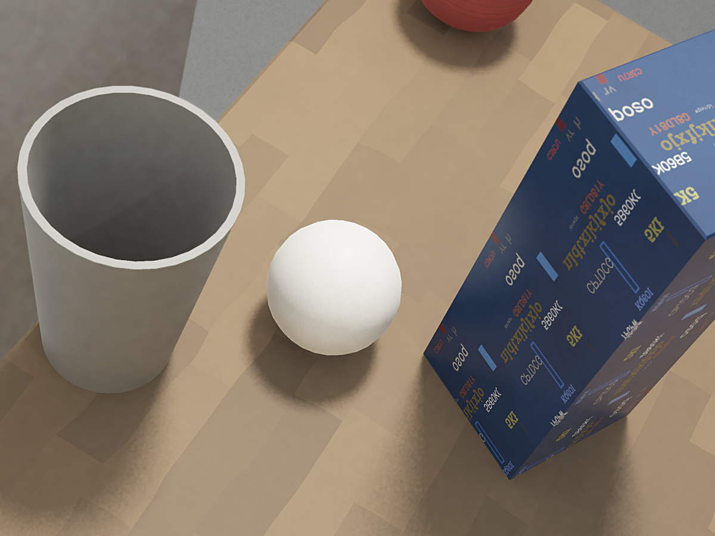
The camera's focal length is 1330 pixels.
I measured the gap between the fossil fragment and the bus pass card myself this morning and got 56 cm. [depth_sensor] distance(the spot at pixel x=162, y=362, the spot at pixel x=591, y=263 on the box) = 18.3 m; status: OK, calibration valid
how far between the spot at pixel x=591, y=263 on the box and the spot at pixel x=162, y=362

That 18.3 m doesn't fit this picture. I'd estimate 18.3 cm.

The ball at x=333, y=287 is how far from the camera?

52.9 cm

